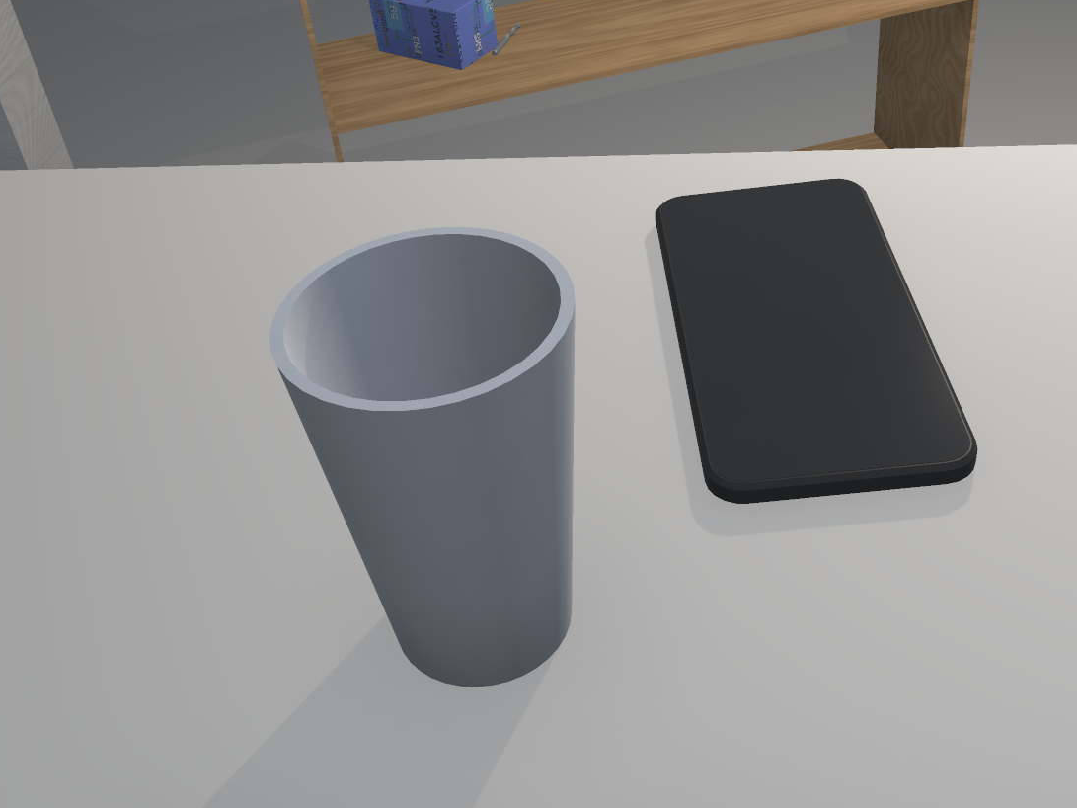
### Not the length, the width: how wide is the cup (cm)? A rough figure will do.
6 centimeters.

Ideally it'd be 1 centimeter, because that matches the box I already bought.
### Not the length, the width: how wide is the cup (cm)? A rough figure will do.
6 centimeters.

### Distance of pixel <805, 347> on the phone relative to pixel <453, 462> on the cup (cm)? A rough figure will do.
17 centimeters.

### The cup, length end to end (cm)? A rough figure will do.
11 centimeters.

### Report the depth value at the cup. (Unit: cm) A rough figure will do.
27 centimeters.

